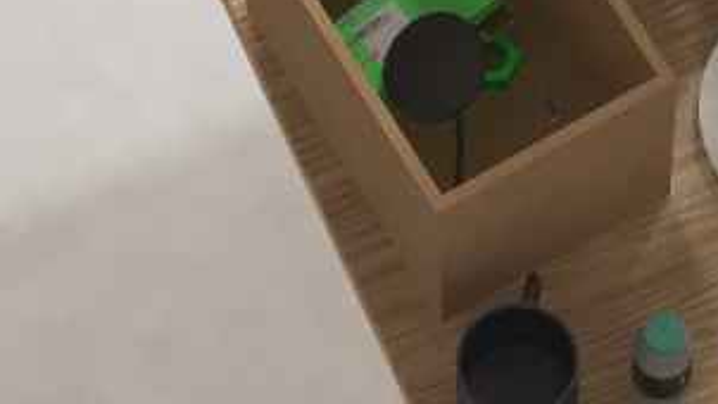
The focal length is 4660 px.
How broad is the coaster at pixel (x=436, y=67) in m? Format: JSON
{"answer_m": 0.08}

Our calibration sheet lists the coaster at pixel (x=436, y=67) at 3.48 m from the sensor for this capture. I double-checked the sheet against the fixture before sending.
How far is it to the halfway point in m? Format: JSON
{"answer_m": 1.74}

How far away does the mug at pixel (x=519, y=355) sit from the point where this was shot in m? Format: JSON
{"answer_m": 3.48}

